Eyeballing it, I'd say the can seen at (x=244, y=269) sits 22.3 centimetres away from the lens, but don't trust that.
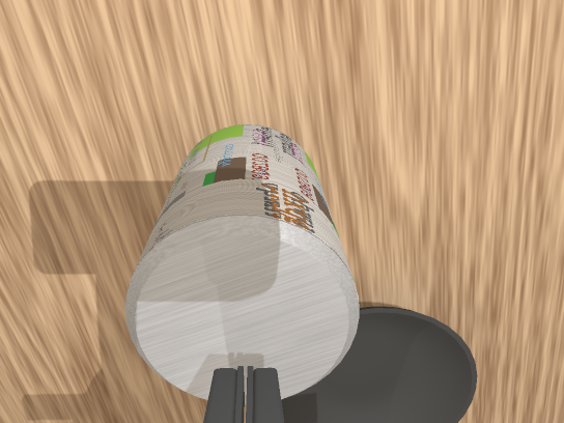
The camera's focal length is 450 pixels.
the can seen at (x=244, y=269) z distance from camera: 12.9 centimetres
